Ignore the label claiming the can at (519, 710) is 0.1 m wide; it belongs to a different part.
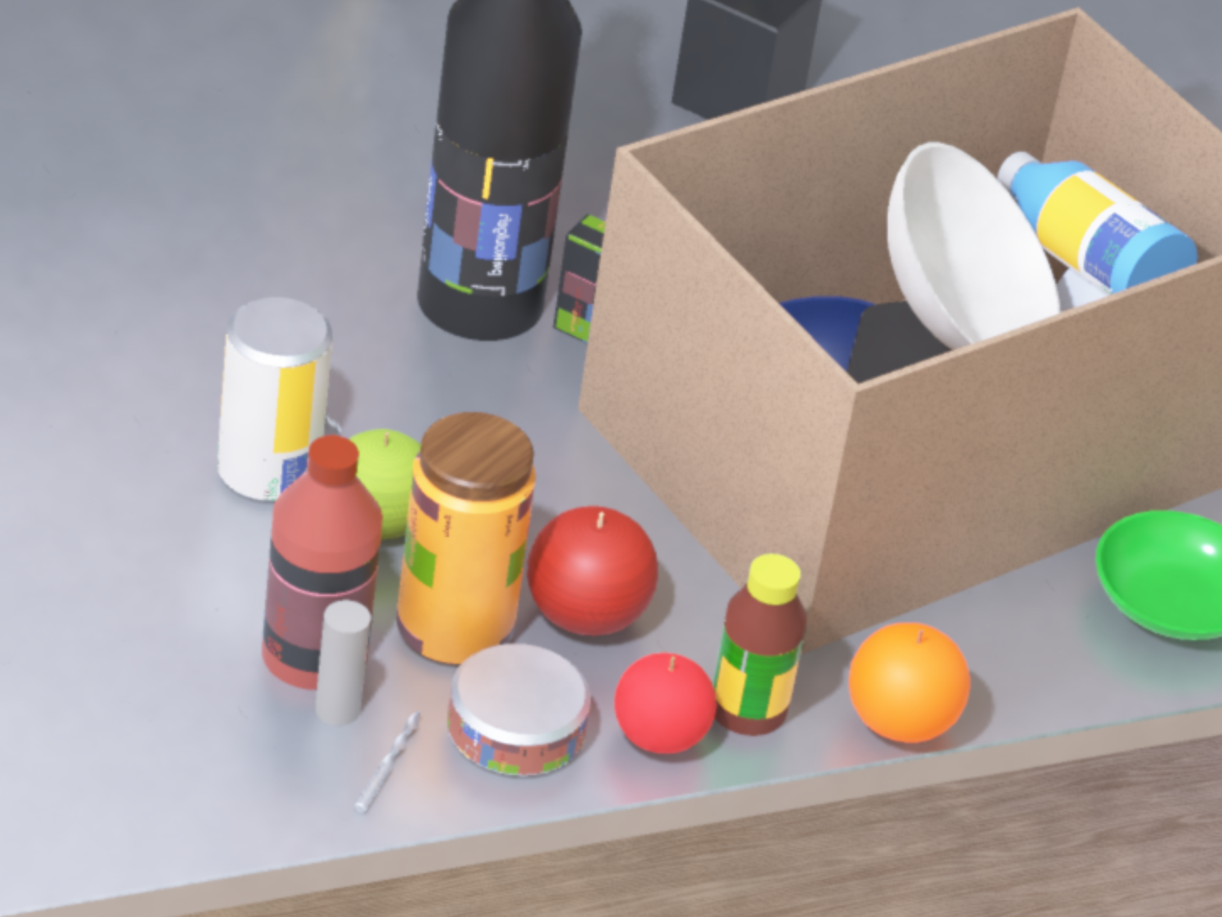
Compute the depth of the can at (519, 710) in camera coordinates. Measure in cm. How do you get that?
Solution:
True size ≈ 8.3 cm
Endpoints: (449, 700), (586, 719)
Apparent size = √((586 - 449)² + (719 - 700)²) = 138 px
Focal length ≈ 3900 px
Distance from the camera = focal length × true size / apparent size = 3900 × 8.3 / 138 = 234.6 cm
